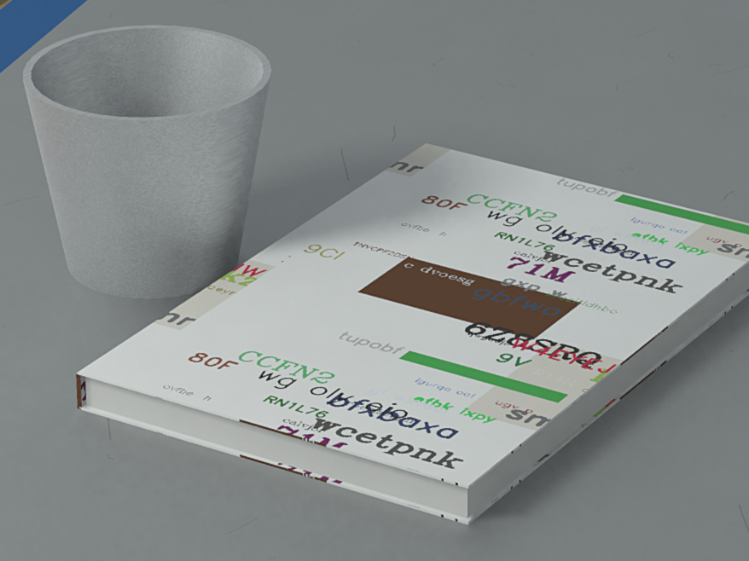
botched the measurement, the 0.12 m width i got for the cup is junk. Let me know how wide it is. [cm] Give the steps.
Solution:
Depth ≈ 143.8 cm
Edges: (43, 161), (255, 161)
Apparent size = 255 − 43 = 212 px
Focal length ≈ 3890 px
Actual size = depth × apparent size ÷ focal length = 143.8 × 212 ÷ 3890 = 7.8 cm
